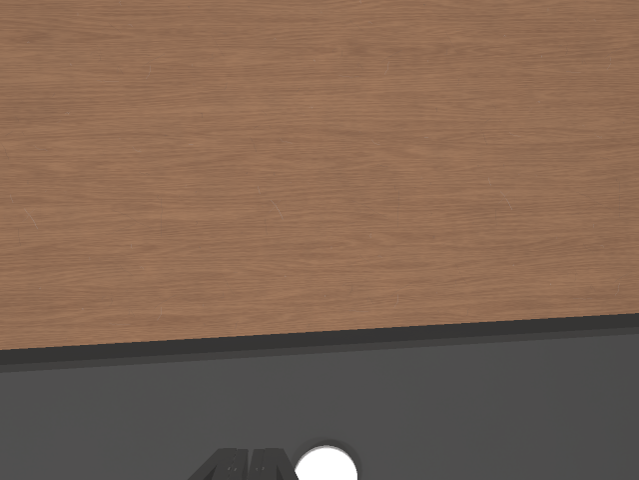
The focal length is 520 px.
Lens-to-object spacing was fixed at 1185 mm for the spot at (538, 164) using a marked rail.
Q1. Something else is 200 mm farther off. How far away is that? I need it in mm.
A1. That would be 1385 mm.

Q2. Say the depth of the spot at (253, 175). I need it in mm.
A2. That's 1135 mm.

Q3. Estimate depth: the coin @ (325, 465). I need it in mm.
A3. That's 229 mm.

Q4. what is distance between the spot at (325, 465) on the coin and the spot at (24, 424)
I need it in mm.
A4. It comes to 130 mm.

